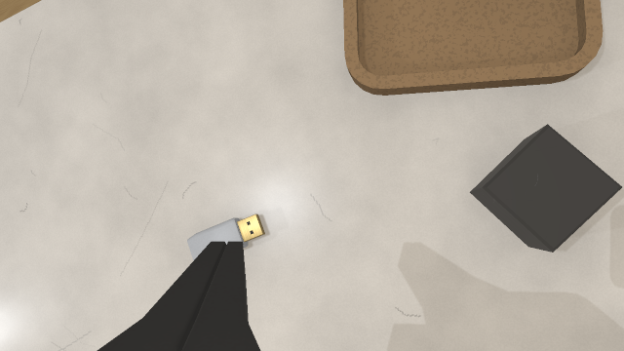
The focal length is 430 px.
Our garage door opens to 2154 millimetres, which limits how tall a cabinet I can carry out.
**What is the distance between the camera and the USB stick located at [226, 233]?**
approximately 239 millimetres

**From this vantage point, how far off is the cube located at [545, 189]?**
approximately 182 millimetres

